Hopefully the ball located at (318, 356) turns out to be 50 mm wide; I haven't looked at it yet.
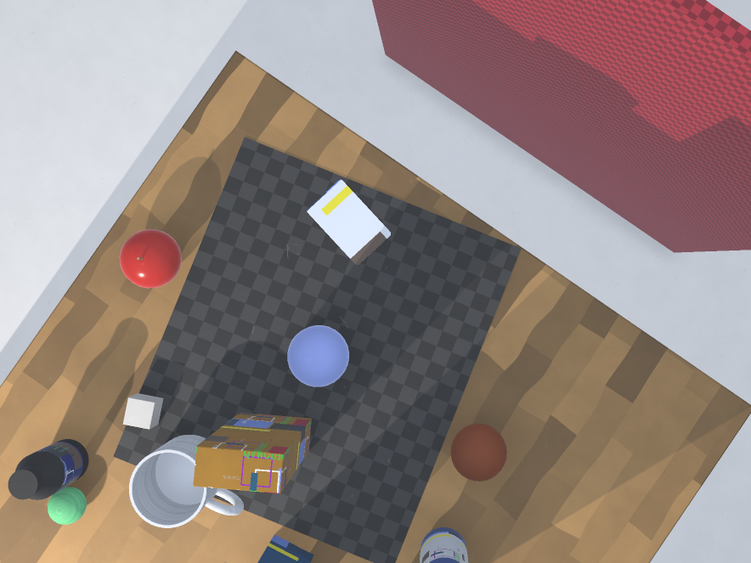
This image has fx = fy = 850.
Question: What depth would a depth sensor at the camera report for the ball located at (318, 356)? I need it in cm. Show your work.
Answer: True size ~ 6.4 cm
Edge pixels: (297, 377), (340, 334)
Apparent size = sqrt((340 - 297)**2 + (377 - 334)**2) = 61 px
Depth = focal length * true size / apparent size = 850 * 6.4 / 61 = 89.2 cm
